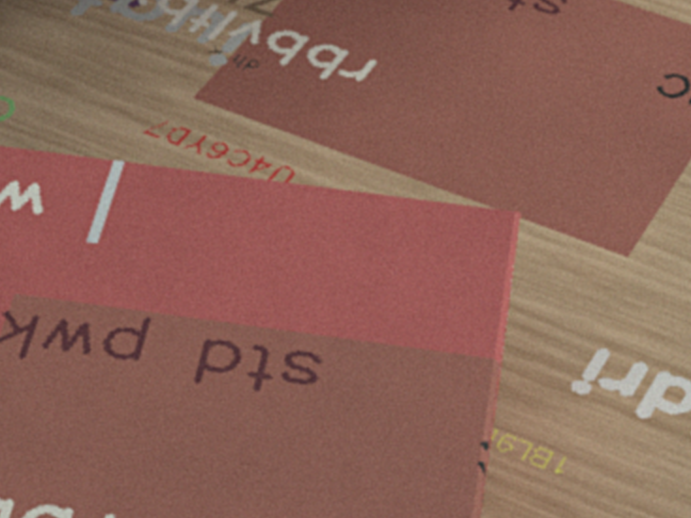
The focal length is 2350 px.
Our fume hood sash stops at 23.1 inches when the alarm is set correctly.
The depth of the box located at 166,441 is 11.3 inches.
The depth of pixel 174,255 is 12.2 inches.
